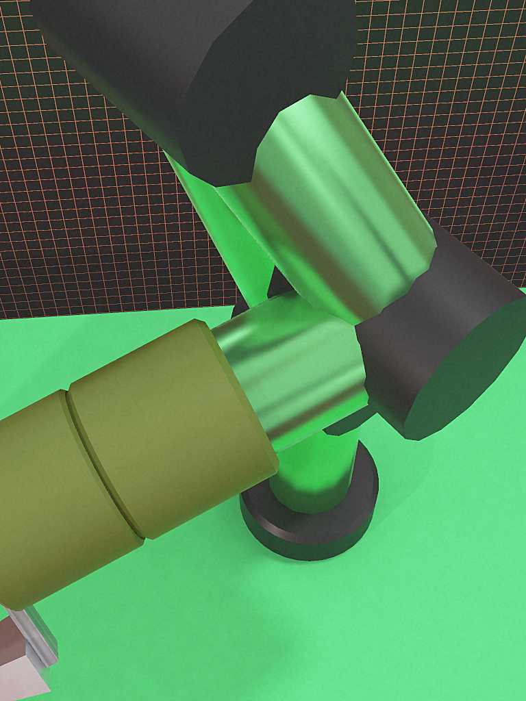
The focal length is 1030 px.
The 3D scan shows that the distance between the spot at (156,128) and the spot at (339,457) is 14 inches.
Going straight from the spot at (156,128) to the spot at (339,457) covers 14 inches.
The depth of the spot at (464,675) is 26.3 inches.
